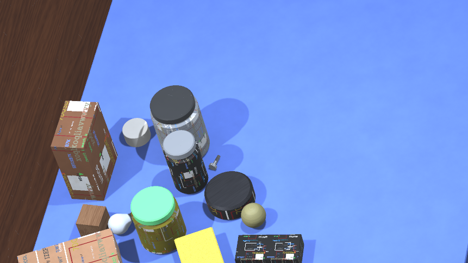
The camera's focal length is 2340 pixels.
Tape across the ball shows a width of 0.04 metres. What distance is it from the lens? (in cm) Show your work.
Physical size = 4.0 cm (from the question)
Edges: (241, 215), (265, 215)
Apparent size = 265 − 241 = 24 px
Depth = focal length × physical size / apparent size = 2340 × 4.0 / 24 = 390.0 cm
